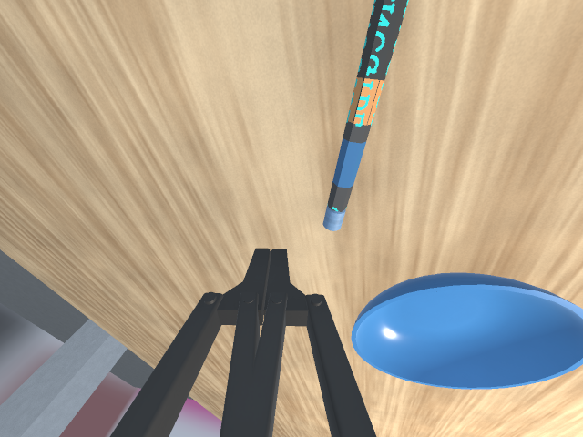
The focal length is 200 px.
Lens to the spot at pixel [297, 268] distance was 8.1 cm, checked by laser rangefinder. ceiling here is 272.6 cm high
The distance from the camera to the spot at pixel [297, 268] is 8.1 cm.
